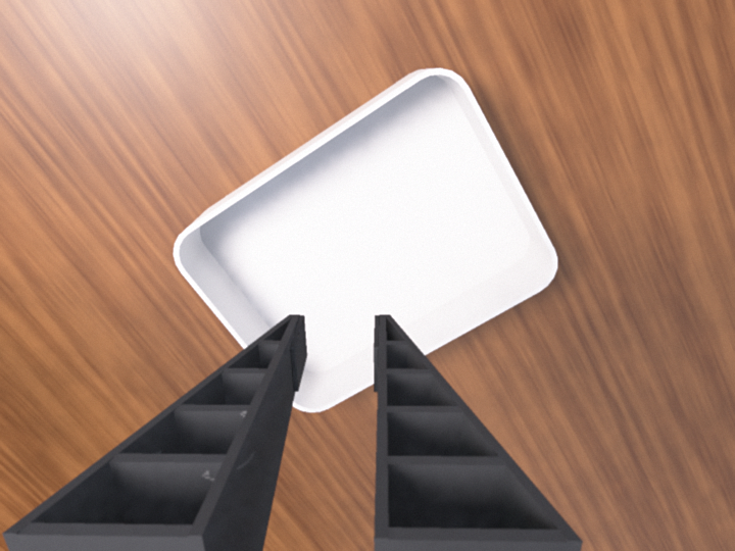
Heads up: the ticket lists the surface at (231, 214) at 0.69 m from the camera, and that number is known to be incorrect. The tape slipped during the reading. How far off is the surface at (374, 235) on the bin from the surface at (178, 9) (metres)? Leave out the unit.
0.2
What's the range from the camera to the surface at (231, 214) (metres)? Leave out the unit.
0.39
